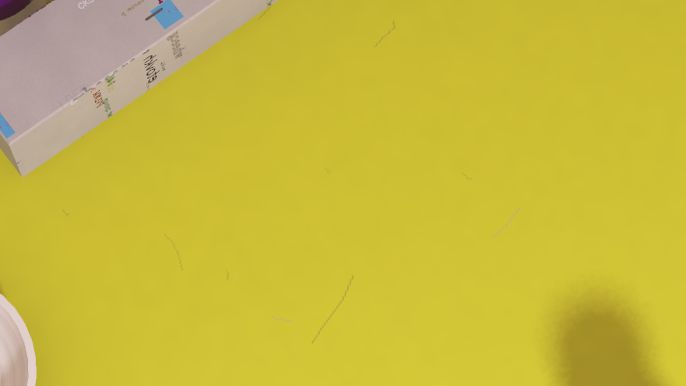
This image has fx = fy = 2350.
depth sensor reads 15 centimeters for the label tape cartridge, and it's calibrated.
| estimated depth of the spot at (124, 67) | 92.1 centimeters |
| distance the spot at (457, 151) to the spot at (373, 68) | 5 centimeters |
